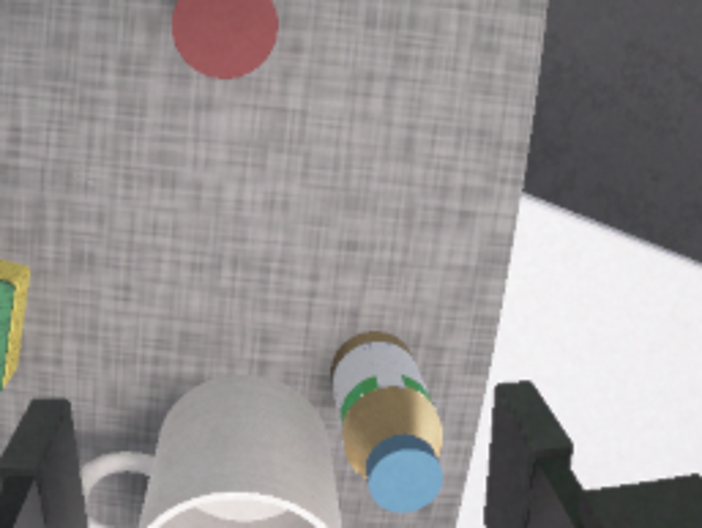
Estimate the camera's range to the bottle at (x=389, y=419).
Around 35.5 cm.

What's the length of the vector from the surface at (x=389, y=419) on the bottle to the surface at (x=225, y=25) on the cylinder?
Straight line: 18.4 cm.

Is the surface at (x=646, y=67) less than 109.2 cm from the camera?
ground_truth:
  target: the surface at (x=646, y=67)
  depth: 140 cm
No

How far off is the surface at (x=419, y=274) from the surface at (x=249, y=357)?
9.9 cm

